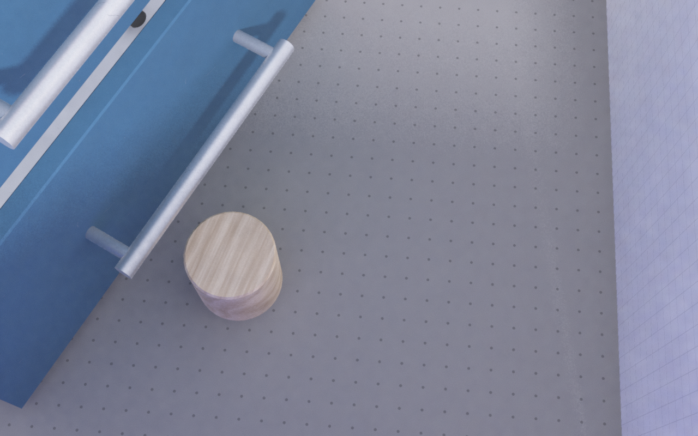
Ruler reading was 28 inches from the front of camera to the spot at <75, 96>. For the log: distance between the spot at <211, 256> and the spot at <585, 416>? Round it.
12 inches
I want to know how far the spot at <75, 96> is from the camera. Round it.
28 inches
